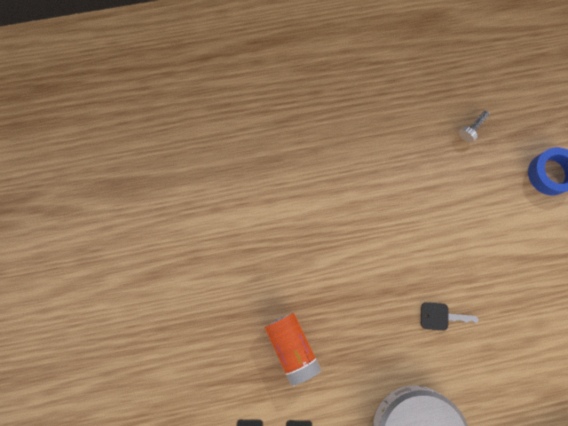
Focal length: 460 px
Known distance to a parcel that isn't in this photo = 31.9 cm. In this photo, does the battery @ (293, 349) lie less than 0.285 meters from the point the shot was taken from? No.
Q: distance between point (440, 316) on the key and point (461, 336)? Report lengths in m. 0.029 meters.
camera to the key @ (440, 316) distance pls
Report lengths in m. 0.473 meters.
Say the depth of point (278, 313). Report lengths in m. 0.478 meters.
